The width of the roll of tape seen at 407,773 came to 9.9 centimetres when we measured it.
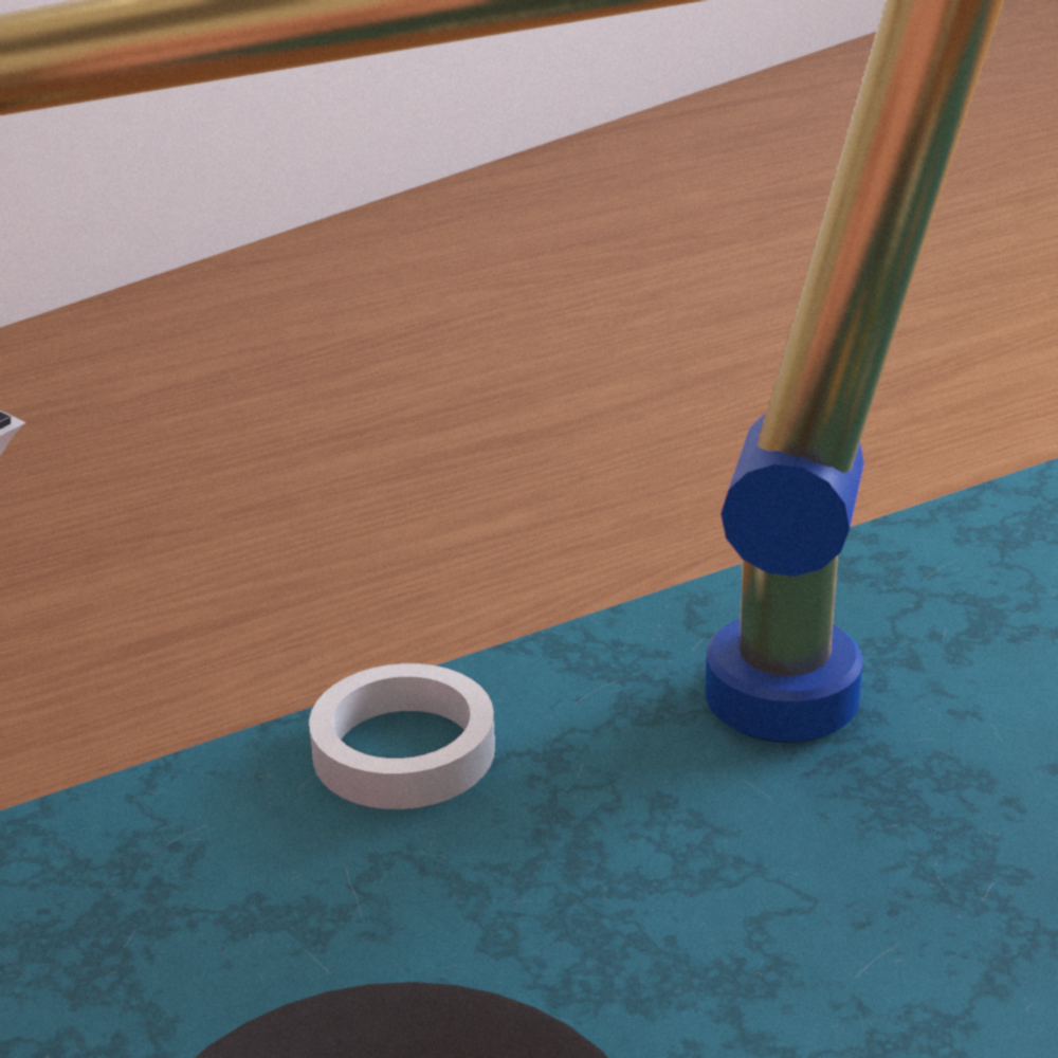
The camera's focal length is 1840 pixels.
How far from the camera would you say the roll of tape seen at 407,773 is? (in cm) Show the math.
Physical span = 9.9 cm (given)
Opposite edges: (311, 744), (493, 728)
Span in the image = √((493 - 311)² + (744 - 728)²) = 183 px
Distance = focal length · physical span / span in the image = 1840 · 9.9 / 183 = 99.5 cm
